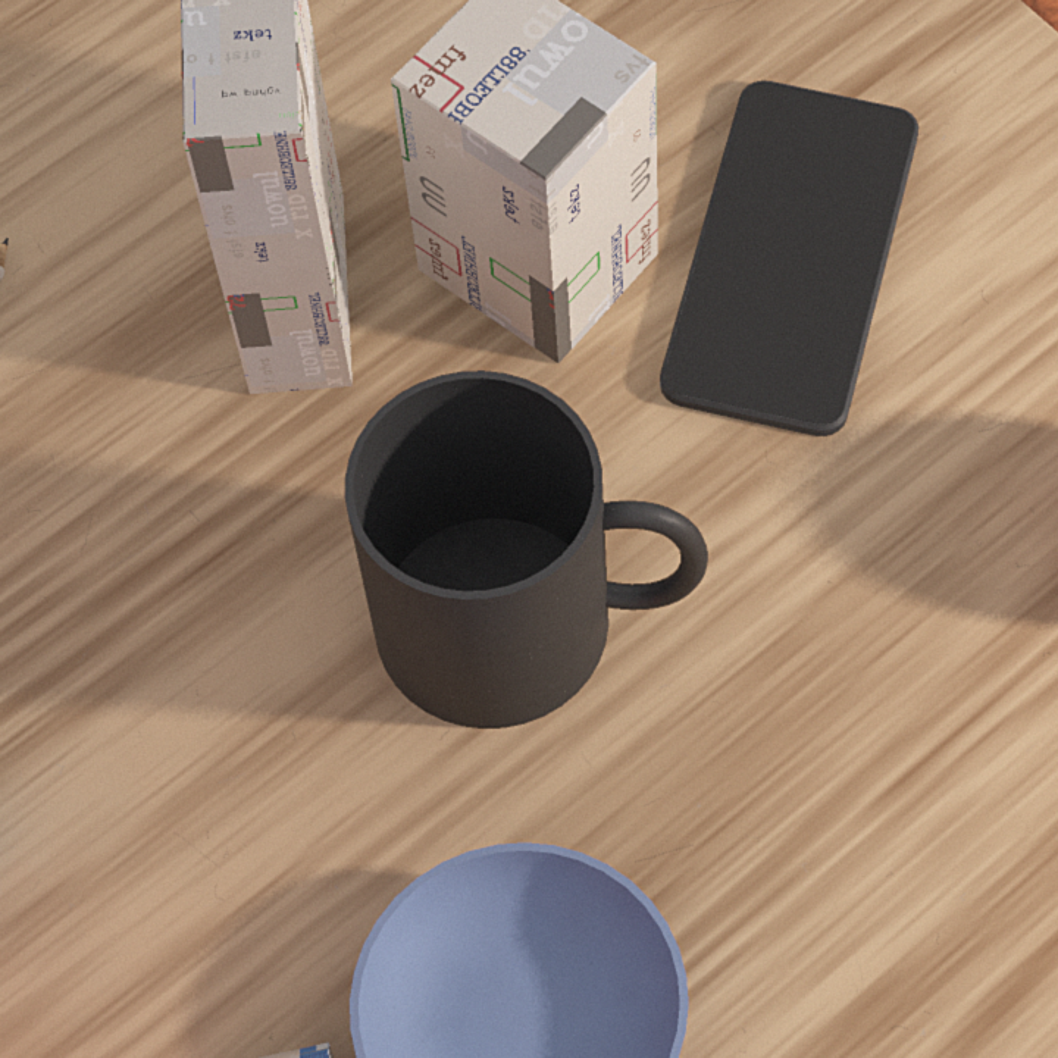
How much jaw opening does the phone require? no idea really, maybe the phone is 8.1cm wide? About 7.5cm.
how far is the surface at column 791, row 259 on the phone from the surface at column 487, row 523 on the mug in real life About 16.6cm.
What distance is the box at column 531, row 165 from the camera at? About 102cm.
